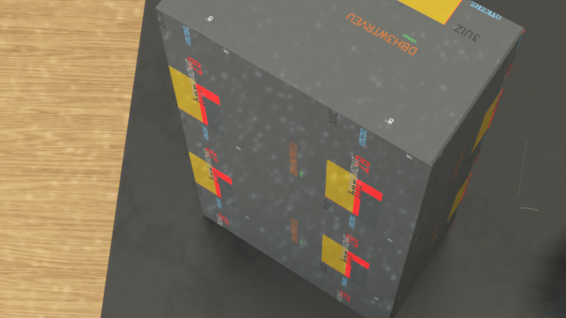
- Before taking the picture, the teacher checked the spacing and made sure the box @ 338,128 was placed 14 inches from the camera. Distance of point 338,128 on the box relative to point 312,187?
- ~2.6 inches
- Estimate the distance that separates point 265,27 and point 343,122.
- ~1.9 inches
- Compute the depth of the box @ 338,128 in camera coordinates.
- 14 inches
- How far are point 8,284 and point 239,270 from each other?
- ~43.9 inches
